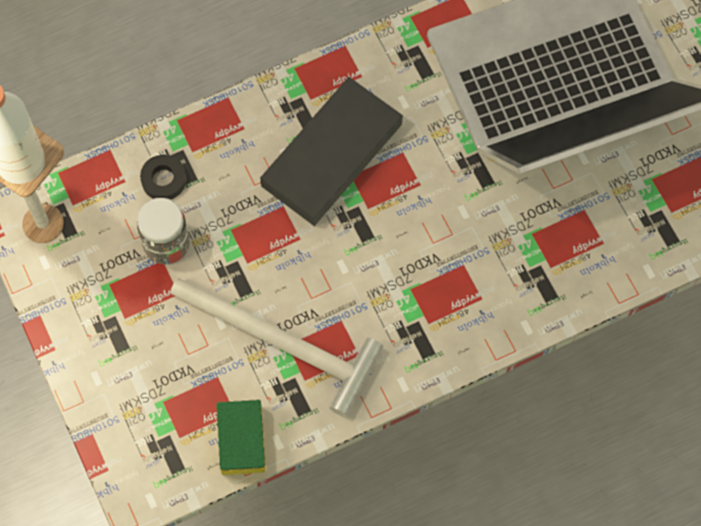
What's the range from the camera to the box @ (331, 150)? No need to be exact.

I'd say 8 feet.

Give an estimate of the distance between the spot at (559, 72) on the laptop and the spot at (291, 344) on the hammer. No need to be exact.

Around 2 feet, point to point.

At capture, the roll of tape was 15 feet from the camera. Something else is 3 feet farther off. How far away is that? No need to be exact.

That would be 18 feet.

